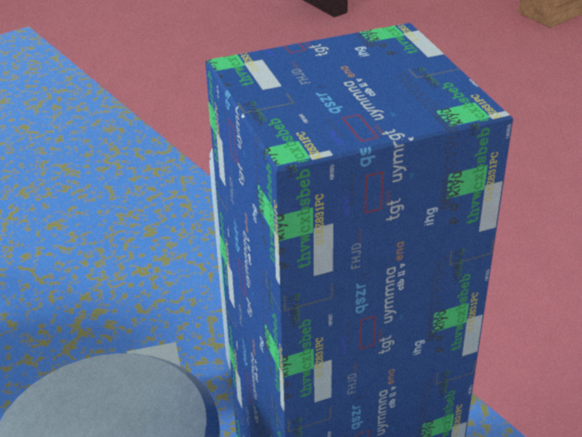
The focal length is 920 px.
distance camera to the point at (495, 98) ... 236.6 cm
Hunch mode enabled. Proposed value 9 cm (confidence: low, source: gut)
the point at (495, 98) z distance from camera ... 236.6 cm
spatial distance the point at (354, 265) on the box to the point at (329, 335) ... 2.7 cm
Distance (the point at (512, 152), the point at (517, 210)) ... 22.8 cm
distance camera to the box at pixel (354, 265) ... 27.1 cm
